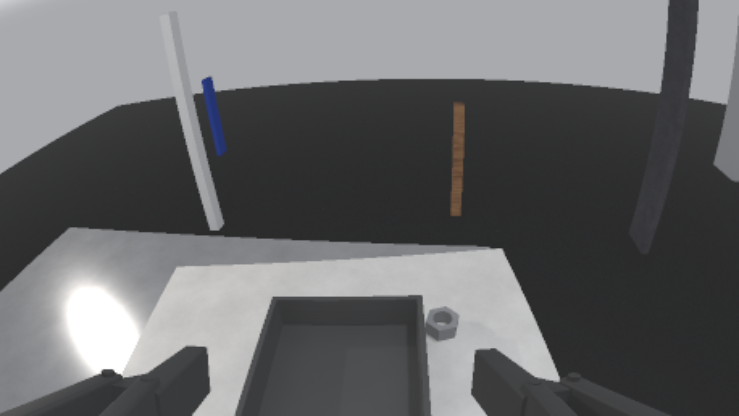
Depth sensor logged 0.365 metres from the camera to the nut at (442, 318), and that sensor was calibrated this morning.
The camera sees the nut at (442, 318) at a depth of 0.365 metres.
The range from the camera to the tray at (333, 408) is 0.288 metres.
